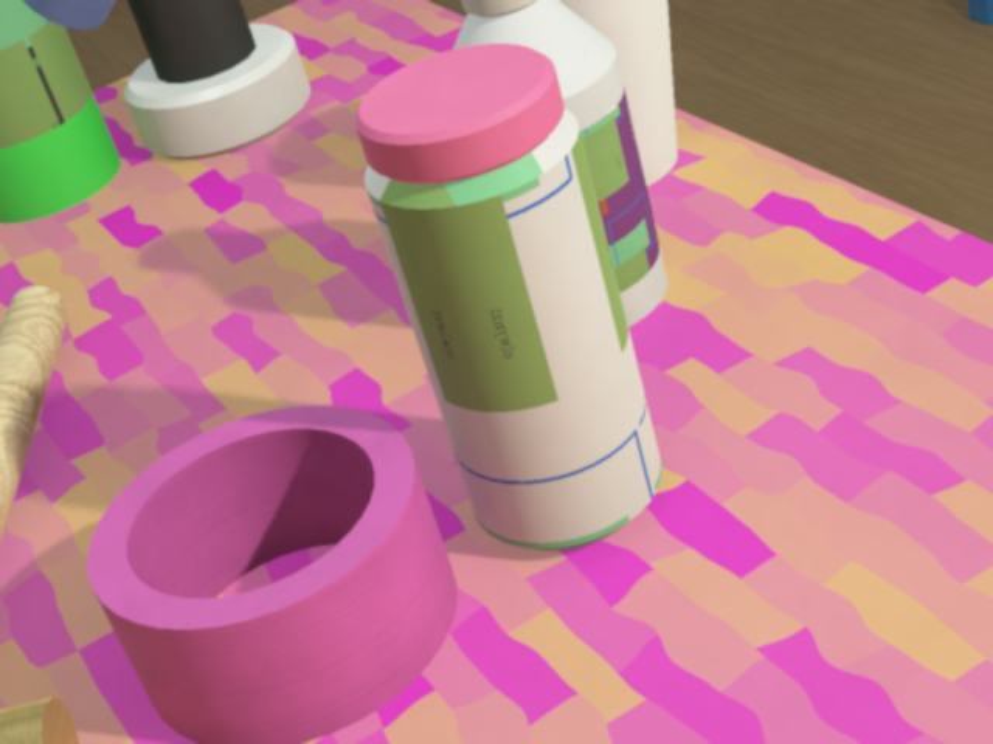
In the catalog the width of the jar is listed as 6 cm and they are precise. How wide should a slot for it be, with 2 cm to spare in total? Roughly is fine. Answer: 8 cm
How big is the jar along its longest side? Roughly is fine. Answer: 15 cm
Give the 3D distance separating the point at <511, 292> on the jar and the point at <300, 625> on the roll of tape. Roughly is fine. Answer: 11 cm
